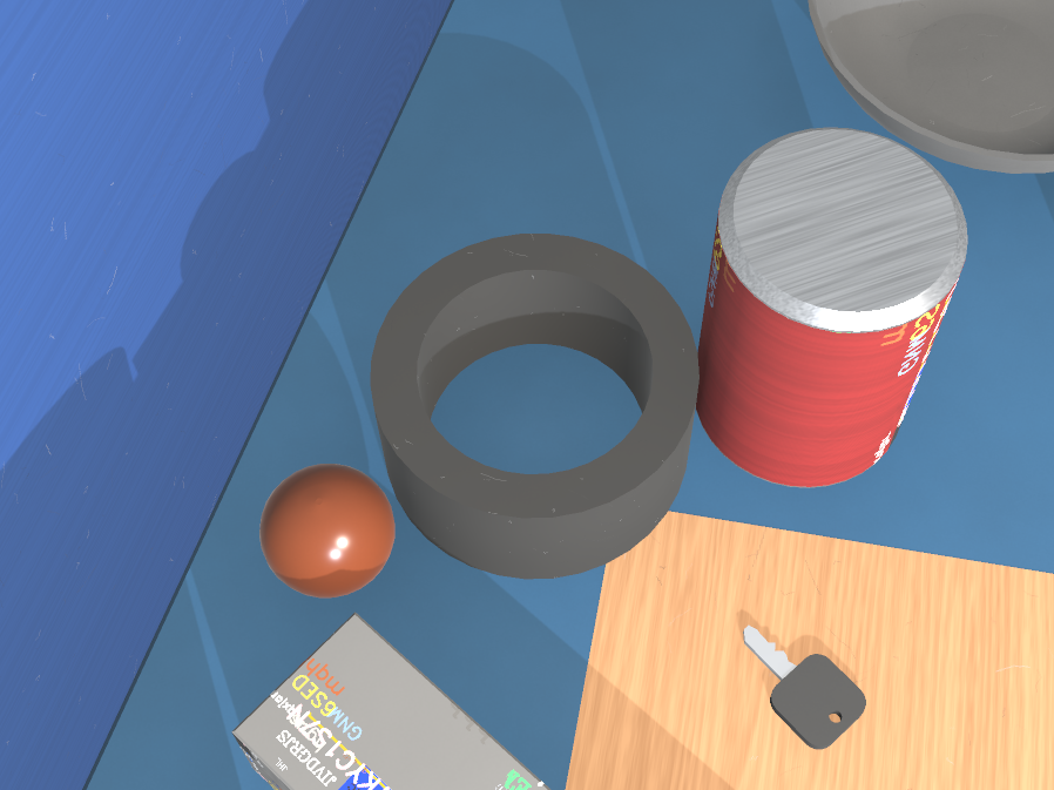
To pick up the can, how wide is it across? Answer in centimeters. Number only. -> 7.1
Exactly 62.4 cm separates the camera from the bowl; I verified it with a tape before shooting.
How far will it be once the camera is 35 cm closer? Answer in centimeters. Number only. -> 27.4
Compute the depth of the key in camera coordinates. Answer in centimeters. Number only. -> 48
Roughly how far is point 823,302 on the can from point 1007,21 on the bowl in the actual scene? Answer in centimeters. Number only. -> 24.7
